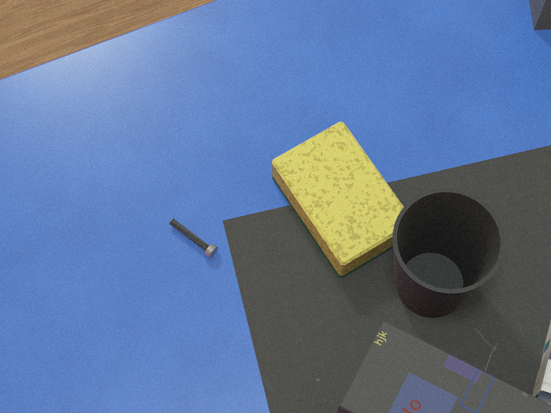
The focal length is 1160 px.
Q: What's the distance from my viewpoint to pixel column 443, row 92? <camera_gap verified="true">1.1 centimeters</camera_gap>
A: Roughly 94.2 centimeters. The 1.1 centimeters figure must have the wrong number or unit.
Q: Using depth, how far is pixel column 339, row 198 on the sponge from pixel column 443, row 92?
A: 14.2 centimeters
